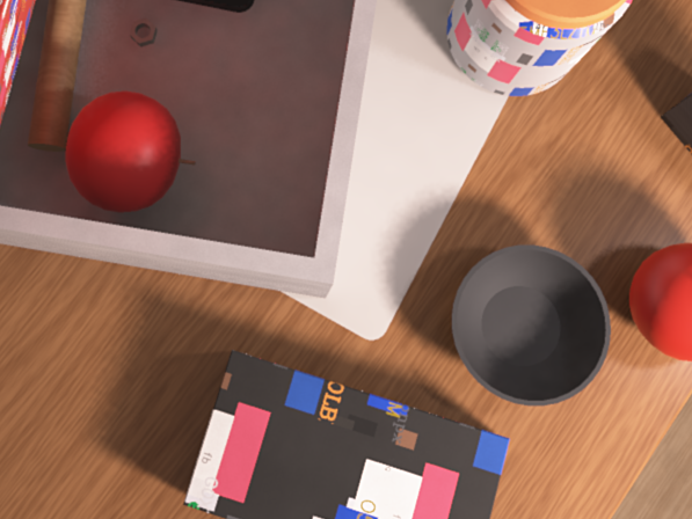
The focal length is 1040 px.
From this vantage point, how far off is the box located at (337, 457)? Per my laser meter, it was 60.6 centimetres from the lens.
60.6 centimetres
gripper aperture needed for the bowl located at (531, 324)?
9.6 centimetres
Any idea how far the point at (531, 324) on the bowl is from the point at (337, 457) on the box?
15.2 centimetres
